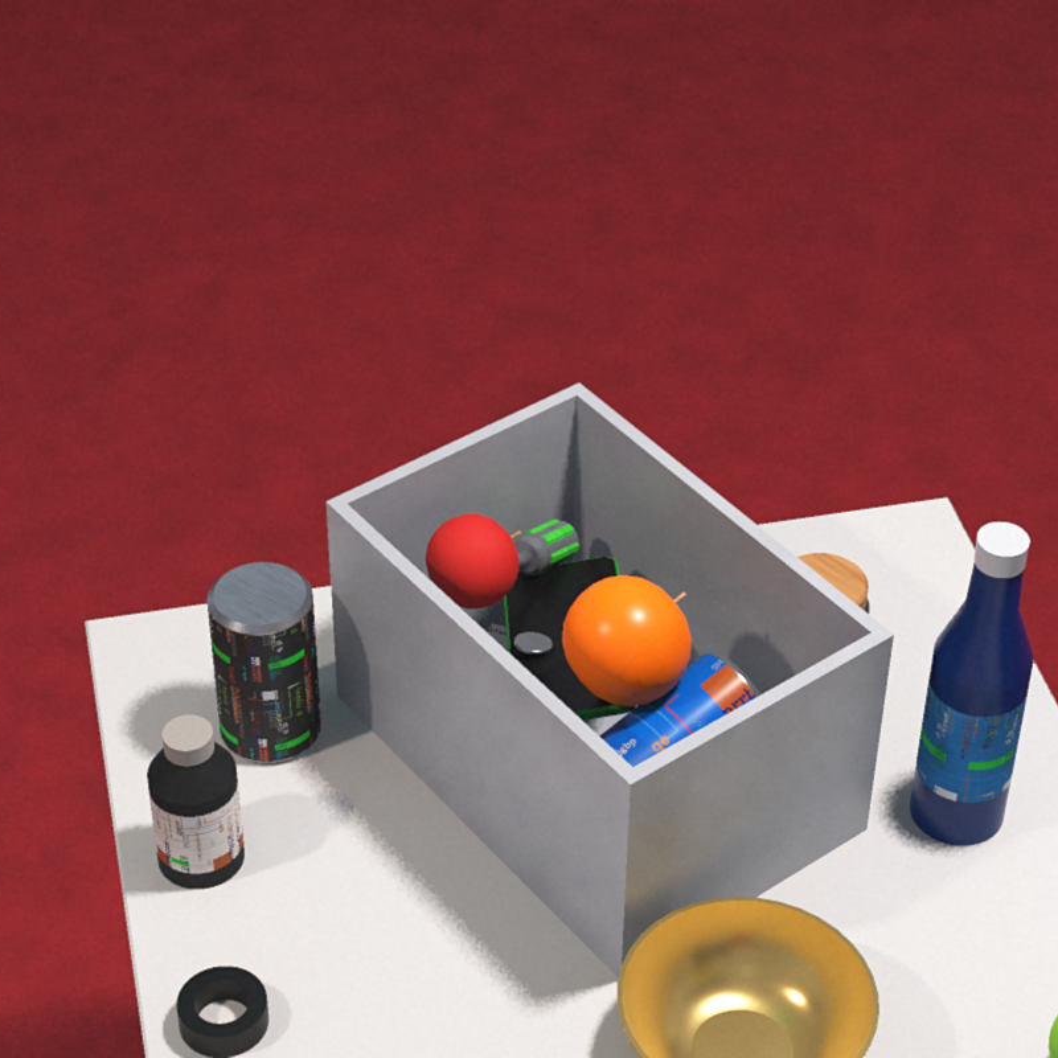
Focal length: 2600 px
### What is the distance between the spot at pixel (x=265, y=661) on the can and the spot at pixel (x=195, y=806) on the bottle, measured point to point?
around 0.4 ft

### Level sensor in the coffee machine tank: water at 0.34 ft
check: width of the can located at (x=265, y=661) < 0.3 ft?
yep

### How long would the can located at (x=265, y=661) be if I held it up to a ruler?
around 0.4 ft

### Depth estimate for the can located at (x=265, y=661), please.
around 5.3 ft

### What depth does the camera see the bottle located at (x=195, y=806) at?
around 5.1 ft

